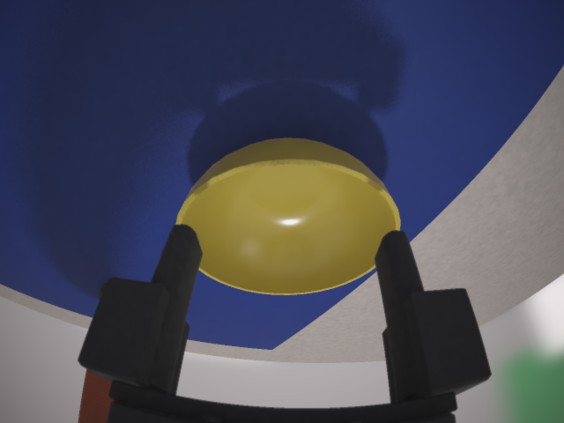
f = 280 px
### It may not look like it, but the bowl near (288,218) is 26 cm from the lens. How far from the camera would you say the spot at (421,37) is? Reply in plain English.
The camera is 13.8 cm from the spot at (421,37).

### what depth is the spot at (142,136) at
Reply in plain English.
Depth: 19.3 cm.

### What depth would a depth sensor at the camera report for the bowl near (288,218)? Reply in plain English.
The camera is 26 cm from the bowl near (288,218).

